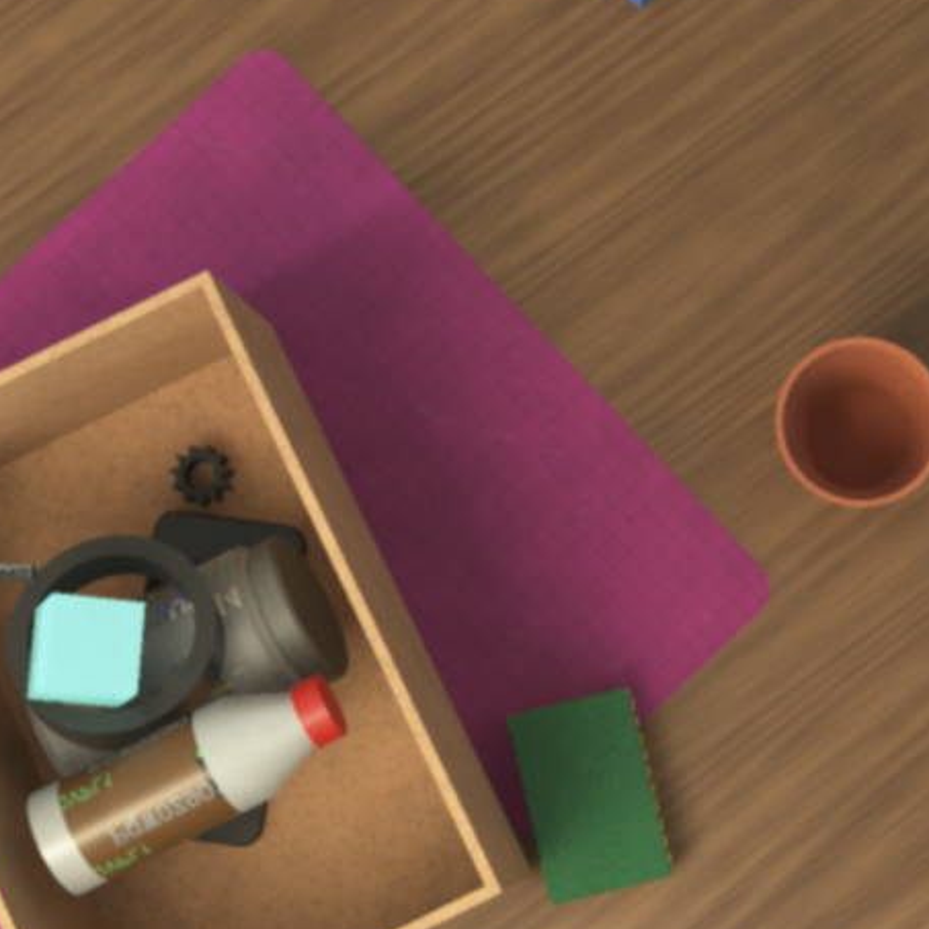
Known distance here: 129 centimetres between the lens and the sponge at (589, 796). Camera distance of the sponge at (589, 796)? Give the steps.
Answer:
Depth ~ 129.0 cm (given)
So the depth is 129.0 cm.
